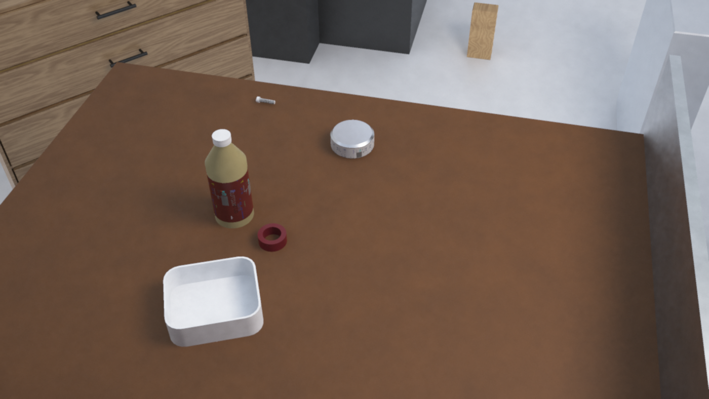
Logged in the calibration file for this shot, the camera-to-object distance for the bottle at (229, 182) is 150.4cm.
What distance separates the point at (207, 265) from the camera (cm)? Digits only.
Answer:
145.9
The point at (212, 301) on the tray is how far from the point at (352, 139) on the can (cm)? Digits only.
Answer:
52.3
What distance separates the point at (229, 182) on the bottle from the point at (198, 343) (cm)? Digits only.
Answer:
32.7
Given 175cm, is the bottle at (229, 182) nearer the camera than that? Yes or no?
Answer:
yes
